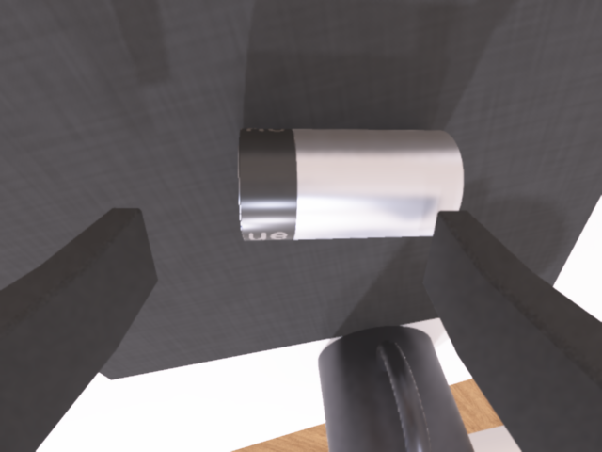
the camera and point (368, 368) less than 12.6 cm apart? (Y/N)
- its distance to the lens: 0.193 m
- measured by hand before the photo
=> N
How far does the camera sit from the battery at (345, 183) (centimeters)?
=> 9.3 cm.
